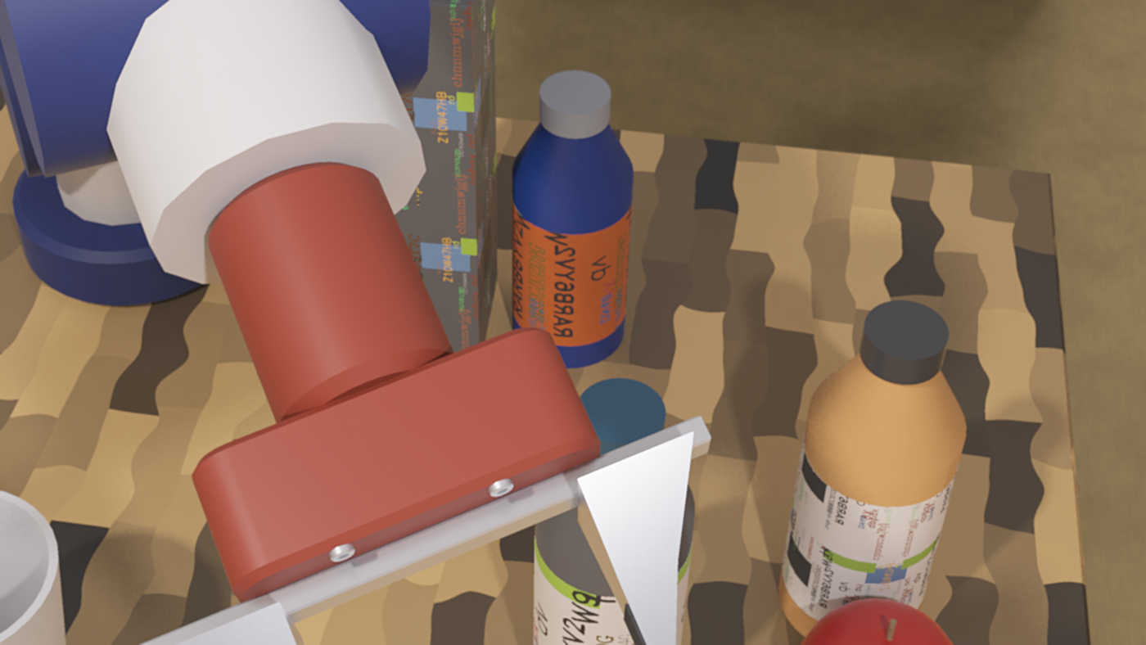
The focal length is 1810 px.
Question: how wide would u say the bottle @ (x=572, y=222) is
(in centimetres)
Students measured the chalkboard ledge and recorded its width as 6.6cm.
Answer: It's about 5.2cm across.

